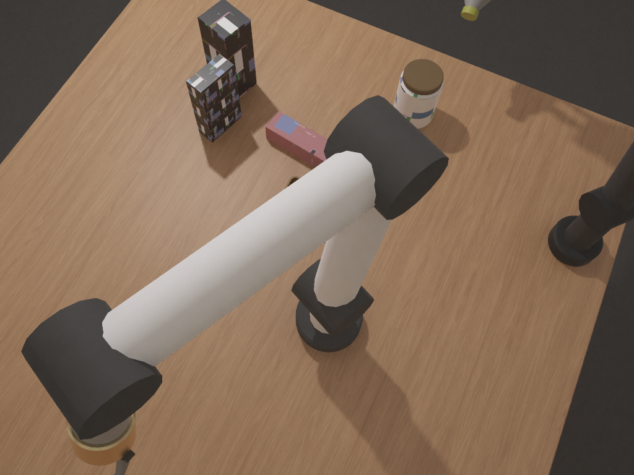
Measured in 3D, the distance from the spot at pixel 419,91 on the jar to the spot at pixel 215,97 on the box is 382 mm.
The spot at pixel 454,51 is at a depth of 2263 mm.
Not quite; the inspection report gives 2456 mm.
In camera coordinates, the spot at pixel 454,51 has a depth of 2456 mm.
